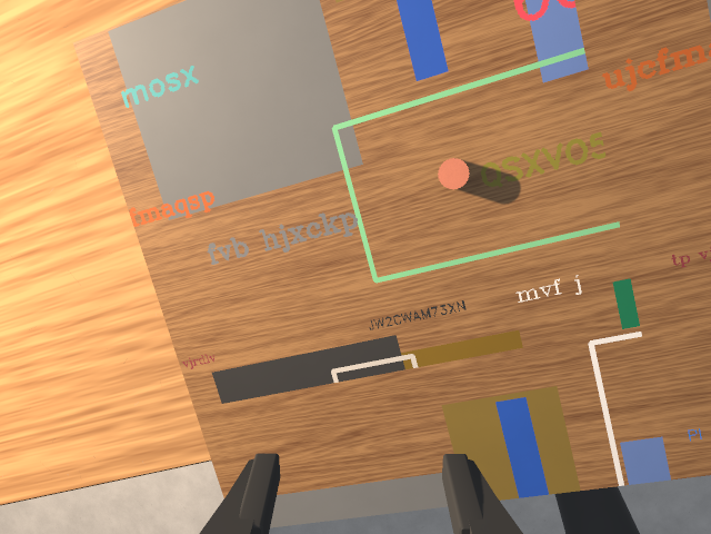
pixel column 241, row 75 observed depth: 15.4 inches.
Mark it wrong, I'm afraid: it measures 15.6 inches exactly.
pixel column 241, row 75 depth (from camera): 15.6 inches.
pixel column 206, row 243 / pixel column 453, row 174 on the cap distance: 8.1 inches.
